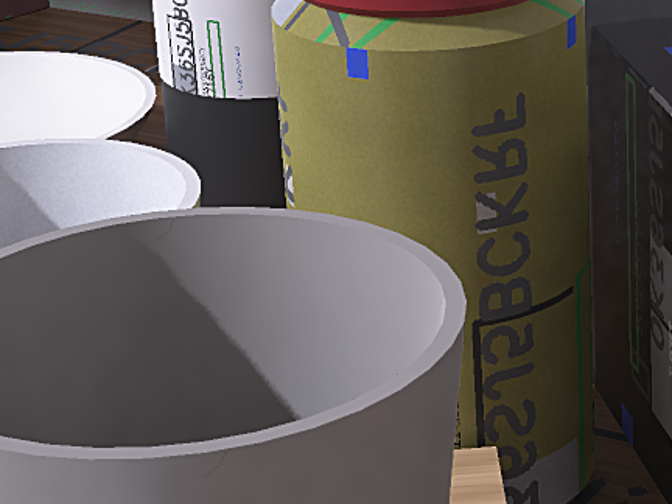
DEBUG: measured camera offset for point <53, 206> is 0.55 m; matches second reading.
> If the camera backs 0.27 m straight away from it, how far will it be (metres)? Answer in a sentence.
It works out to 0.82 m.
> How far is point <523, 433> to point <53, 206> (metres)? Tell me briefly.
0.133 m
